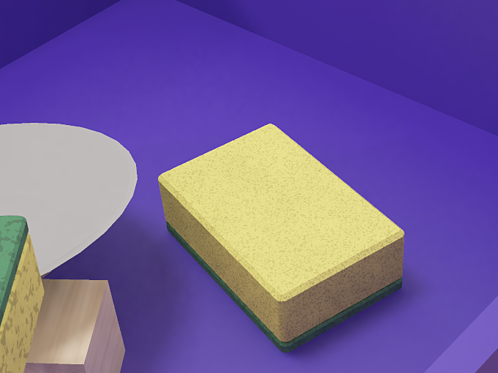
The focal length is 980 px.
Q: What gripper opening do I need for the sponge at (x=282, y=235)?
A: About 0.072m
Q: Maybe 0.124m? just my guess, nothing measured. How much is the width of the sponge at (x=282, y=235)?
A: About 0.072m
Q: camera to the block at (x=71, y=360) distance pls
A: About 0.361m
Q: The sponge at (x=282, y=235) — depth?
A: About 0.414m
